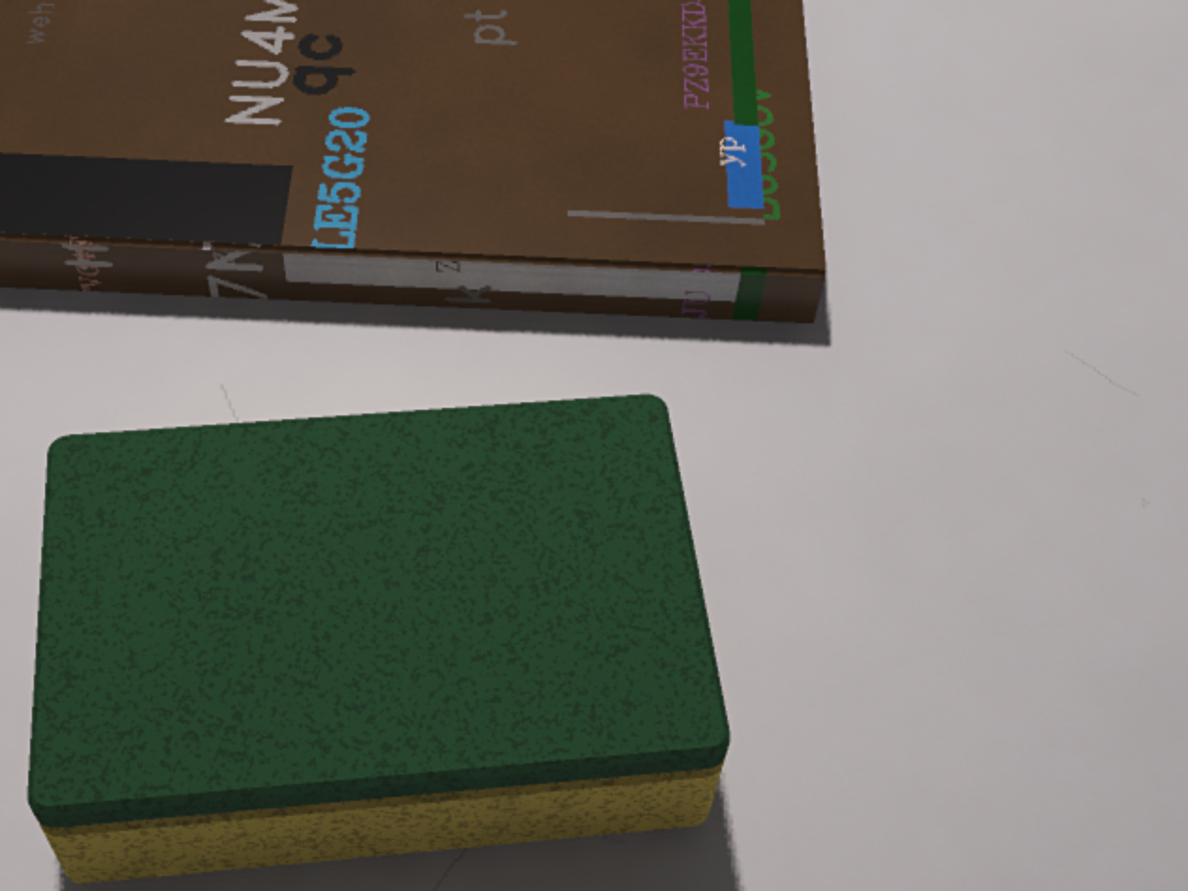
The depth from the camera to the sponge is 0.24 meters.
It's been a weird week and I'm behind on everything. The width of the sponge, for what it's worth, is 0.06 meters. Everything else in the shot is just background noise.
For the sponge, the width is 0.06 meters.
